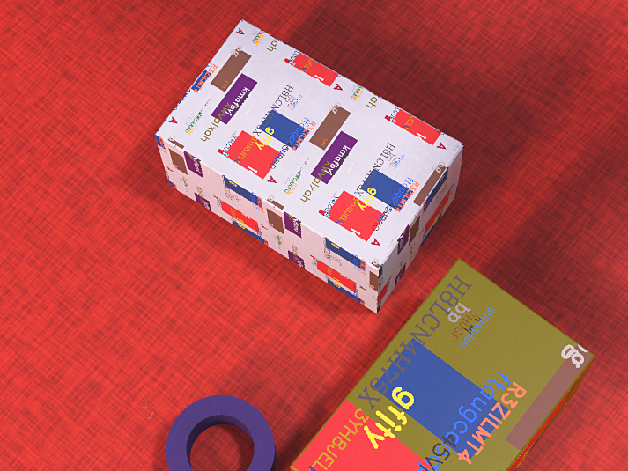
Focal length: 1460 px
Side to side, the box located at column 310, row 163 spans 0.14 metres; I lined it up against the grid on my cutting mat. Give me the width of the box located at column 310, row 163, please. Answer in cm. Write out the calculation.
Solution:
Actual span ≈ 14.0 cm (as stated)
No estimate is needed, so the answer is 14.0 cm.
